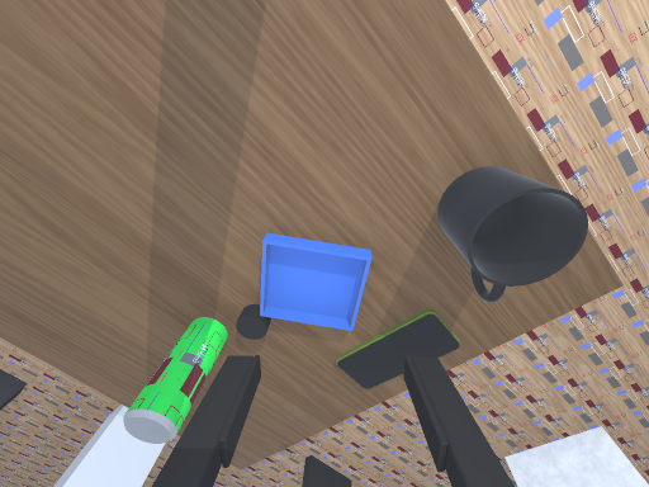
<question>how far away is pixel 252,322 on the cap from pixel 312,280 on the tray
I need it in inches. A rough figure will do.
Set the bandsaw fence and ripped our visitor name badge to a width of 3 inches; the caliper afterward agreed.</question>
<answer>4 inches.</answer>
